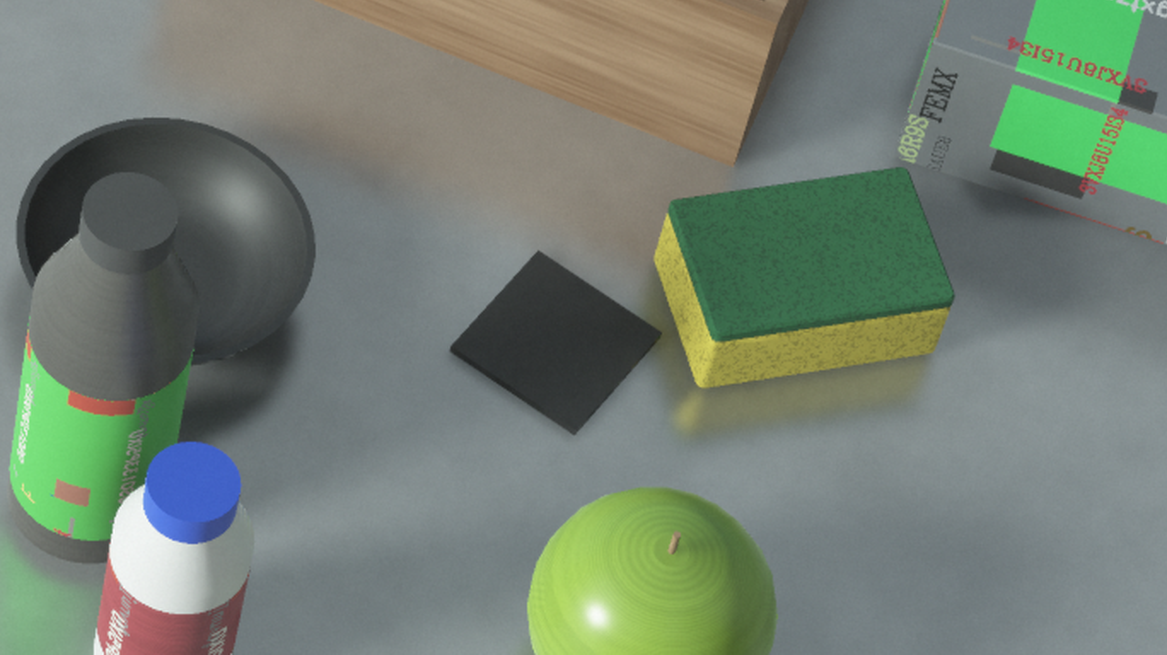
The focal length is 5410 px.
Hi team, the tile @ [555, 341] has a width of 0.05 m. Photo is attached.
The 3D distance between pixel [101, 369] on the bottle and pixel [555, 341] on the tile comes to 0.21 m.
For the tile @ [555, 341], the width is 0.05 m.
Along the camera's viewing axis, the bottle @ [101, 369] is 1.6 m out.
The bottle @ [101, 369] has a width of 0.05 m.
